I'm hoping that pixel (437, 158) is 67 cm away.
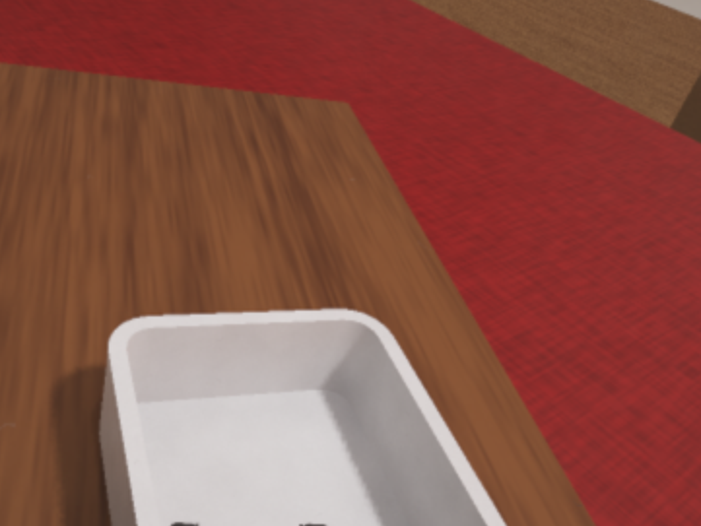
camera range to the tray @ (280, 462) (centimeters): 24.6
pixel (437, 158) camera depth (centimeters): 48.3
